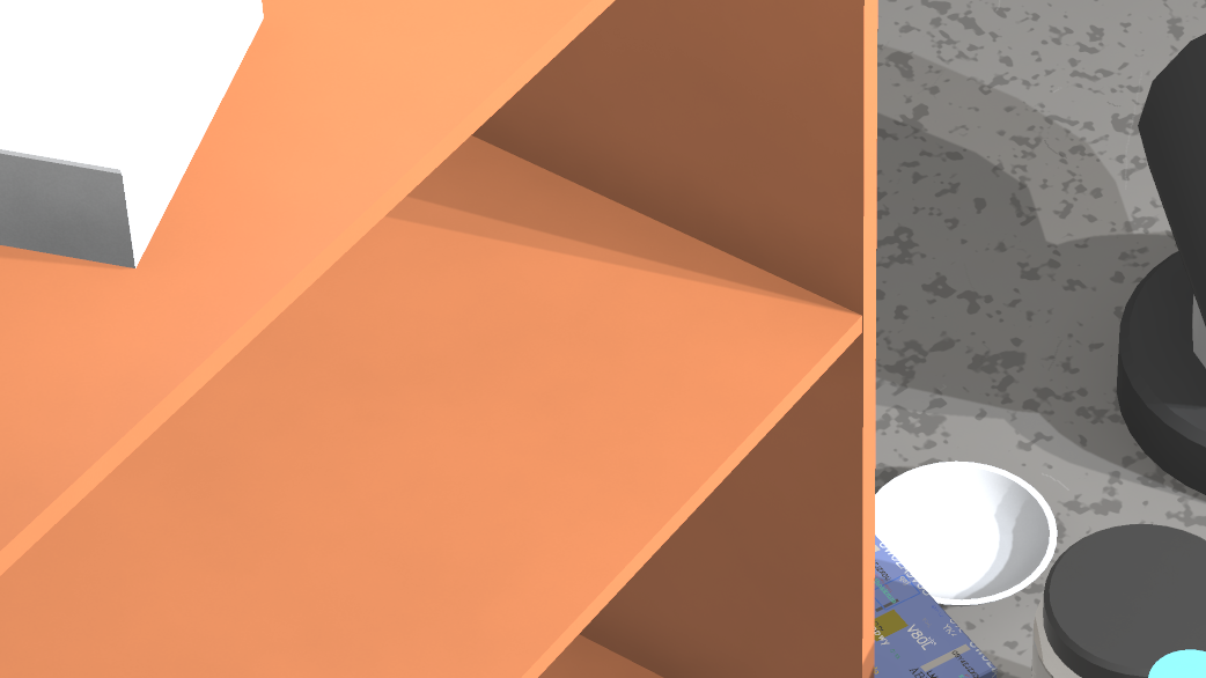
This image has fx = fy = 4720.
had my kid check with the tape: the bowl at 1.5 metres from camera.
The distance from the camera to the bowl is 1.5 metres.
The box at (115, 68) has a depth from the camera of 1 metre.
